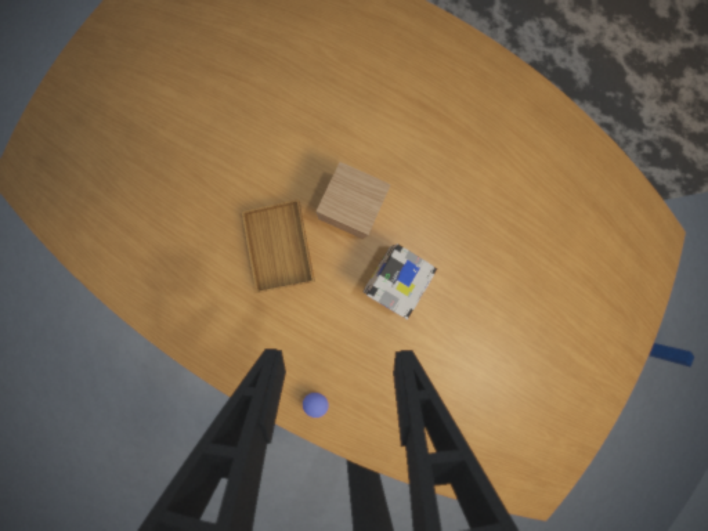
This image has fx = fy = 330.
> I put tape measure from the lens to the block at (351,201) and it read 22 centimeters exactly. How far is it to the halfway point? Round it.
11 centimeters
